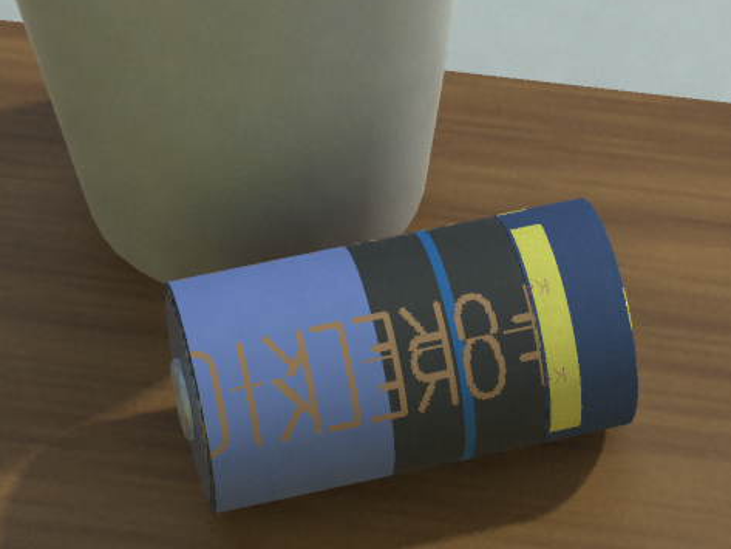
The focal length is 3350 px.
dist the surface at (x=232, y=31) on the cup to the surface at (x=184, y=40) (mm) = 7
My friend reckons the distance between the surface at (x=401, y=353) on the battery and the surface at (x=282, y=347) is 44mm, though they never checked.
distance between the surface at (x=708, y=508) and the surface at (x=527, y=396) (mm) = 33
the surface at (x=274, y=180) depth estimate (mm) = 479
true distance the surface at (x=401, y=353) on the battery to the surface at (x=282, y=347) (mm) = 16
